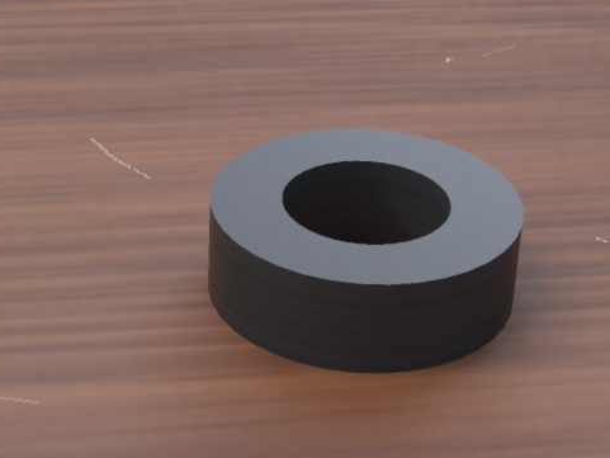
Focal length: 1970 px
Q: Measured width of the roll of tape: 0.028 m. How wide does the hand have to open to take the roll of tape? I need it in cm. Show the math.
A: Physical size = 2.8 cm, as given
There's nothing to calculate: the width is 2.8 cm.
